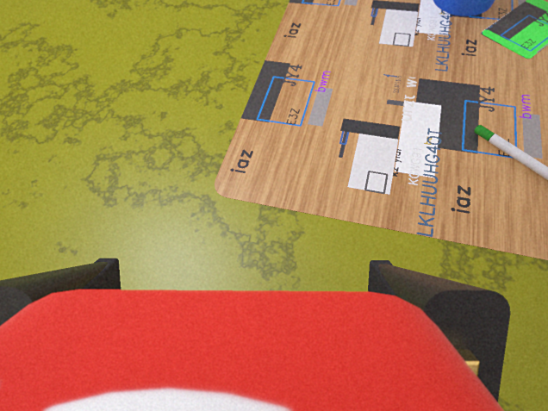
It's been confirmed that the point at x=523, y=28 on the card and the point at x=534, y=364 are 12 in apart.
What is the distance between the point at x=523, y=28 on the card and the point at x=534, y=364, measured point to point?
12 in, as you mentioned.
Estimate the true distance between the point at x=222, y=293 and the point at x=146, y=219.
Straight line: 9.6 in.
